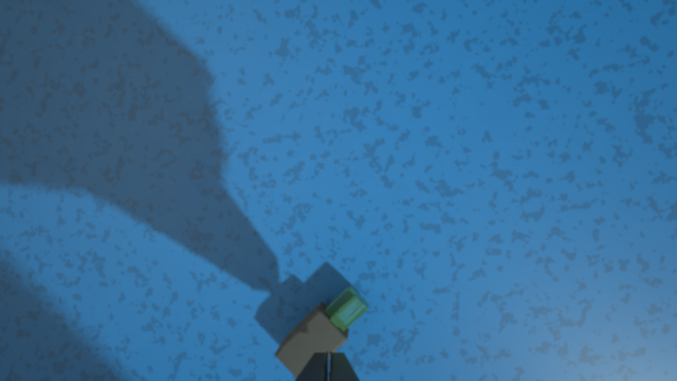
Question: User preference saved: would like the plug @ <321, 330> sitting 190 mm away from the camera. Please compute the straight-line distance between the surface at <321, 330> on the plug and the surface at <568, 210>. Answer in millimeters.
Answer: 118 mm

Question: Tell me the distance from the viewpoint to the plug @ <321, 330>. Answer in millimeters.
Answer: 162 mm

